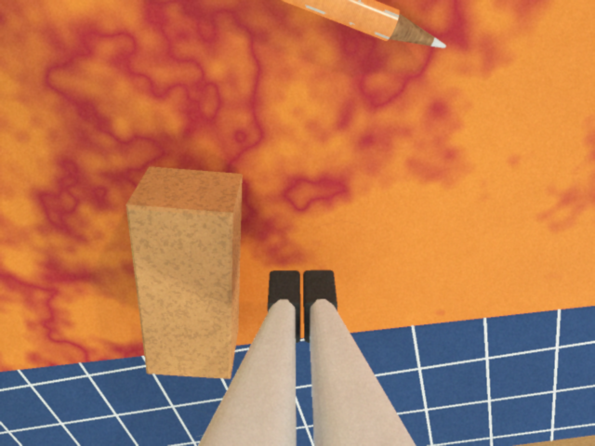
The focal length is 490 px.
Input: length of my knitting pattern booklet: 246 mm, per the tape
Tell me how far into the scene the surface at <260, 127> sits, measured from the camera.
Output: approx. 135 mm
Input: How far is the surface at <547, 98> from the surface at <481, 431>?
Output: approx. 148 mm
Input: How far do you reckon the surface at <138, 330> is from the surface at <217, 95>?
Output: approx. 94 mm
